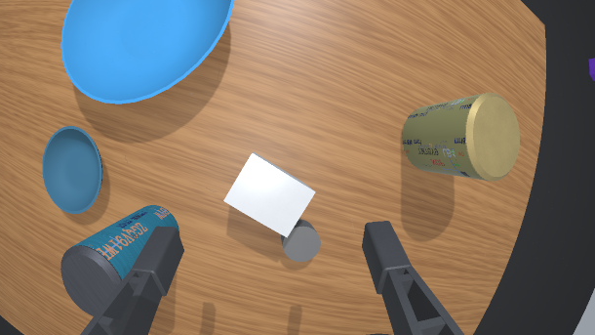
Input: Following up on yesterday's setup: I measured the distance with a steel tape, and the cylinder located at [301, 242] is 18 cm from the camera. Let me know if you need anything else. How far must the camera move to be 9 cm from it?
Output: 9 cm
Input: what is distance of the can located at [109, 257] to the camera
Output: 9.3 cm
